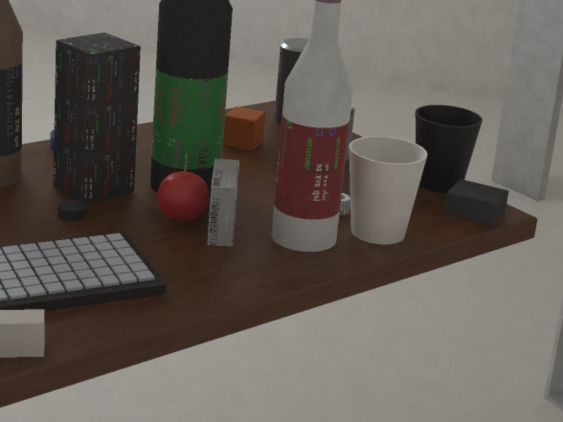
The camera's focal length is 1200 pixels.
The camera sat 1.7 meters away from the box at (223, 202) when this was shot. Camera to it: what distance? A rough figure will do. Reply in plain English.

Using the given value, 1.7 meters.

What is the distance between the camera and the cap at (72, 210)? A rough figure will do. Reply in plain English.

Depth: 1.8 meters.

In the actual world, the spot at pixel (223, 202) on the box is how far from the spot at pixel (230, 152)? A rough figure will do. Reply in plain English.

I get 0.4 meters.

